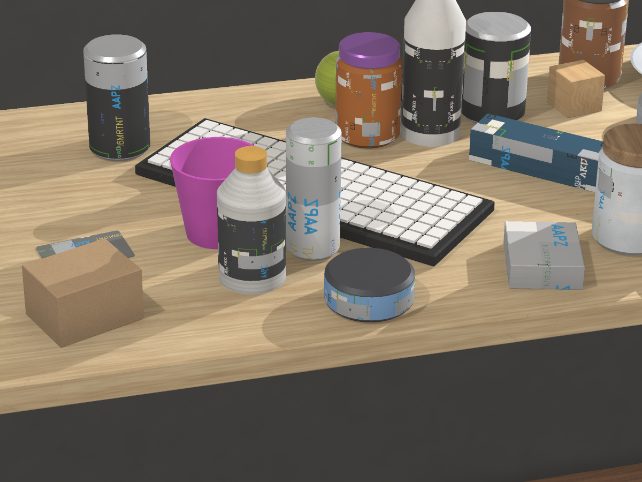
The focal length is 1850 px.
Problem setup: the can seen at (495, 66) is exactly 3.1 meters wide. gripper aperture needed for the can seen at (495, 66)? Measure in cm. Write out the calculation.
3.1 meters can't be right, so I'll go by the picture.
Distance from the camera: about 204.1 cm
Edge pixels: (464, 66), (527, 69)
Span in pixels = sqrt((527 - 464)^2 + (69 - 66)^2) = 63 px
Physical span = distance from the camera * span in pixels / focal length = 204.1 * 63 / 1850 = 7.0 cm
